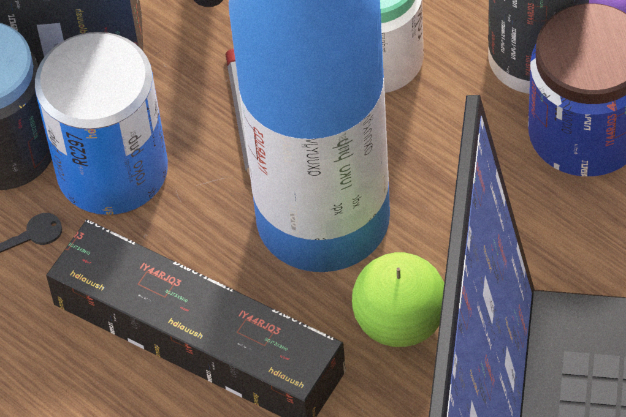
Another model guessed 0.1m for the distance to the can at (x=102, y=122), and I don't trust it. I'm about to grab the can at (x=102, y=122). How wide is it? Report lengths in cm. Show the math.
Depth ≈ 166.1 cm
Edge pixels: (46, 135), (159, 112)
Apparent span = sqrt((159 - 46)^2 + (135 - 112)^2) = 115 px
Focal length ≈ 2620 px
True span = depth * apparent span / focal length = 166.1 * 115 / 2620 = 7.3 cm
